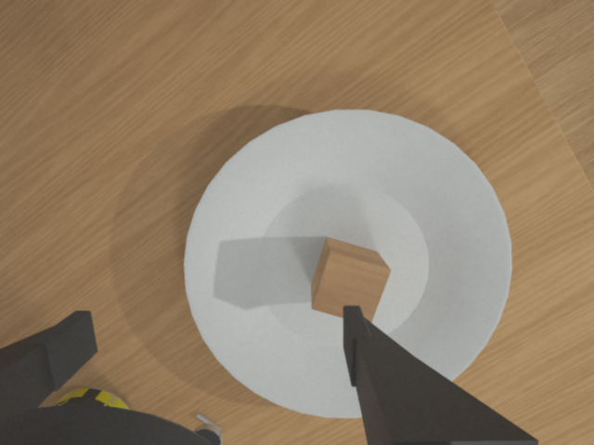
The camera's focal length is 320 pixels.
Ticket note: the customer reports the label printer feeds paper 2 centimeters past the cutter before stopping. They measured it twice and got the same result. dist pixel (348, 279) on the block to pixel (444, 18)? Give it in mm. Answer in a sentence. The vector from pixel (348, 279) on the block to pixel (444, 18) has a length of 168 millimetres.
